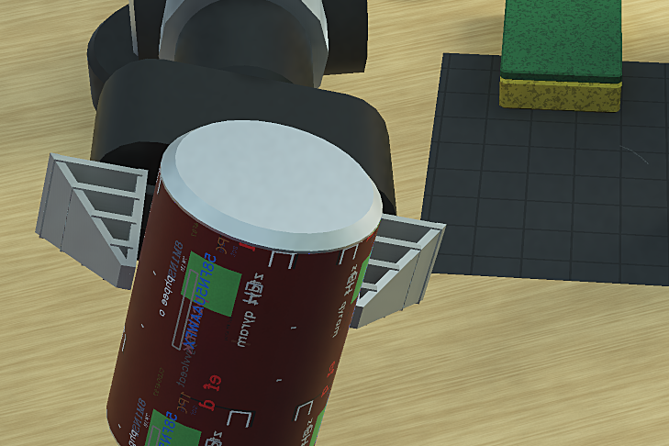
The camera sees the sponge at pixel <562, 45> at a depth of 114.2 centimetres.
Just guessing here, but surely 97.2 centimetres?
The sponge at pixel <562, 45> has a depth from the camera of 114.2 centimetres.
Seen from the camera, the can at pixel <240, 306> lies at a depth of 65.8 centimetres.
